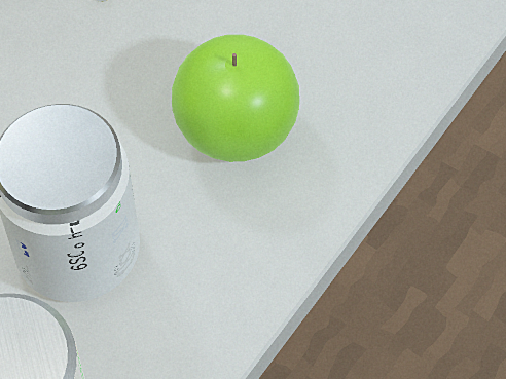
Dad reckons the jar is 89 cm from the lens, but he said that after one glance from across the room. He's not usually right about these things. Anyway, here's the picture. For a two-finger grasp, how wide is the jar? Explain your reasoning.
Distance ≈ 75.7 cm
Edges: (0, 213), (131, 192)
Apparent span = √((131 - 0)² + (213 - 192)²) = 133 px
Focal length ≈ 1390 px
Actual span = distance × apparent span / focal length = 75.7 × 133 / 1390 = 7.2 cm
